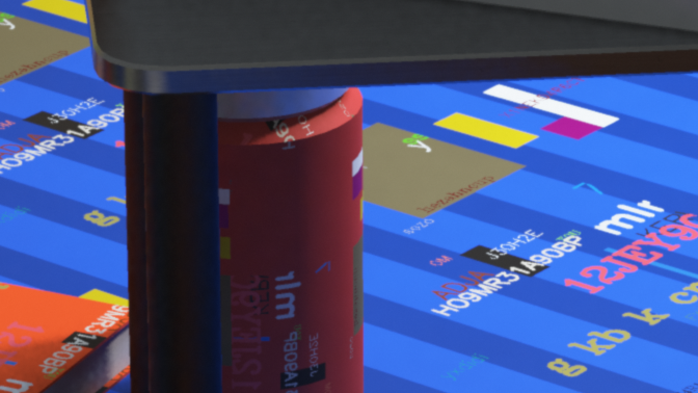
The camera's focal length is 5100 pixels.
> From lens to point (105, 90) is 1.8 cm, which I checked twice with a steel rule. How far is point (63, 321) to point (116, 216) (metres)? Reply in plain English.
About 0.12 meters, straight-line.
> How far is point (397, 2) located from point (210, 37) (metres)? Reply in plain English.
About 0.05 meters apart.
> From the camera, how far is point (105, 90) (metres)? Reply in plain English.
It looks closer to 1.76 meters, so I'd double-check that 1.8 cm.
